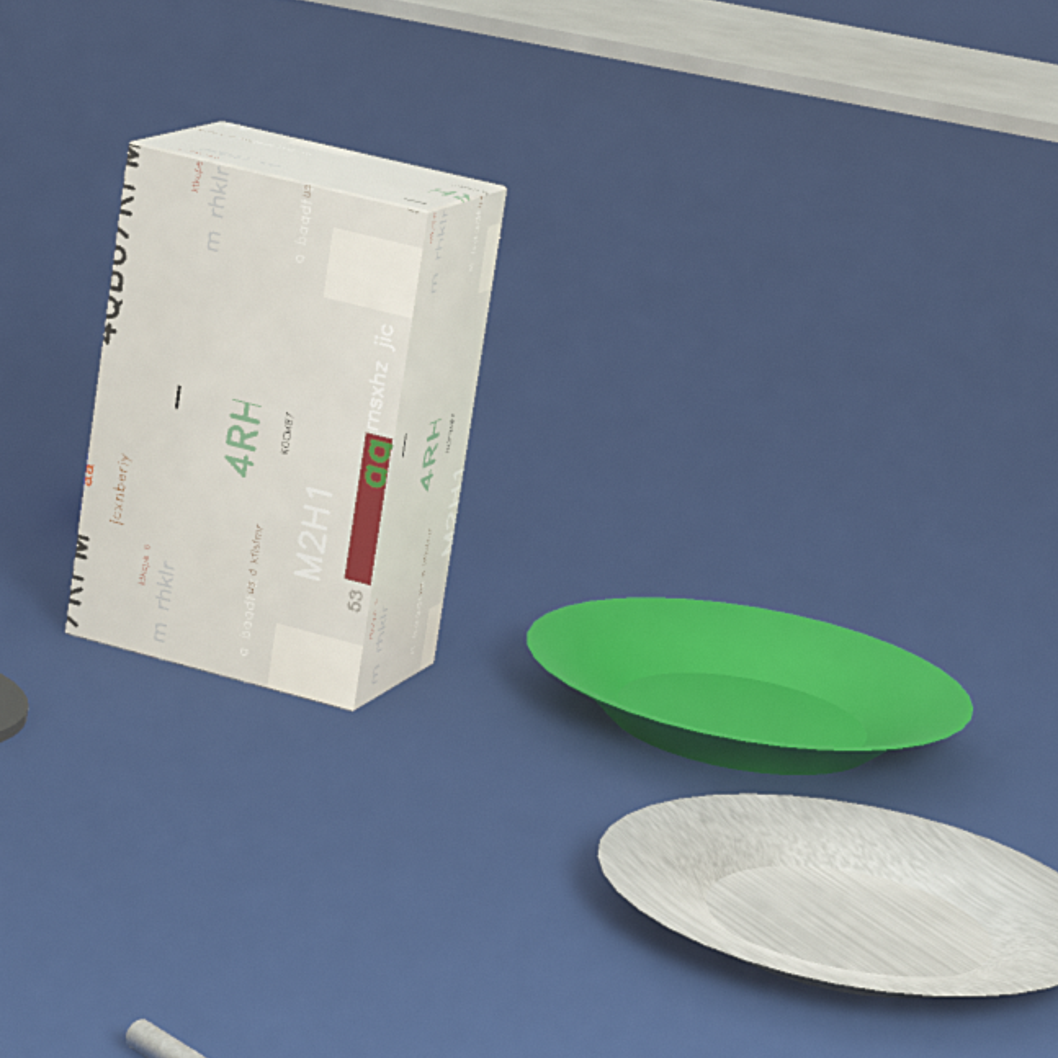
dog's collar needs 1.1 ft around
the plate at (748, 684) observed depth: 4.3 ft.
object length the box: 0.6 ft.
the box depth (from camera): 4 ft.
